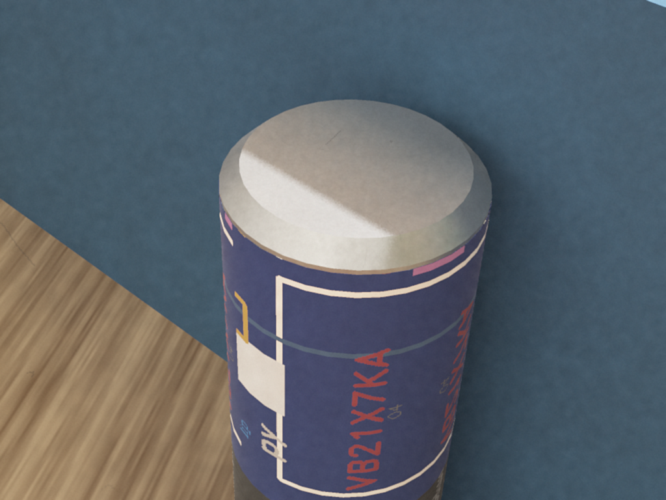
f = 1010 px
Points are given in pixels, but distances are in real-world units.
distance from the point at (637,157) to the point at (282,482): 10.2 cm
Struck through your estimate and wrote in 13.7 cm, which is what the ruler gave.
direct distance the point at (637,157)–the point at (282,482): 13.7 cm
